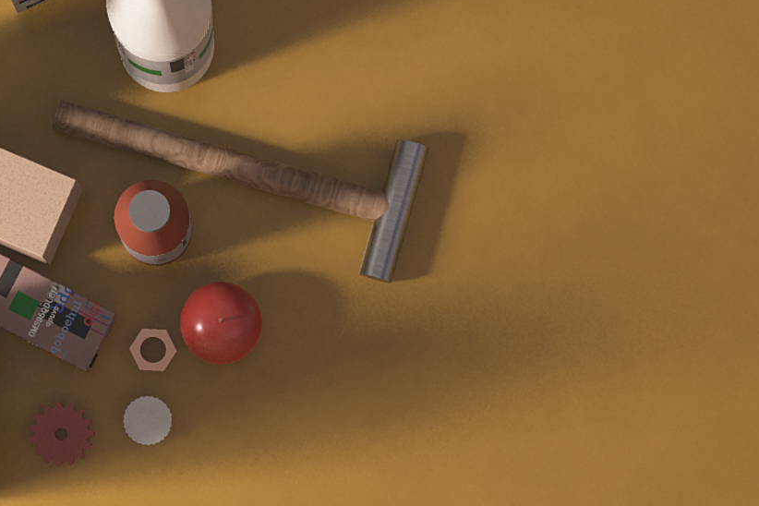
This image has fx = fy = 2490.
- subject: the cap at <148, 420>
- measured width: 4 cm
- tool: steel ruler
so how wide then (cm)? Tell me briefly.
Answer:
4 cm
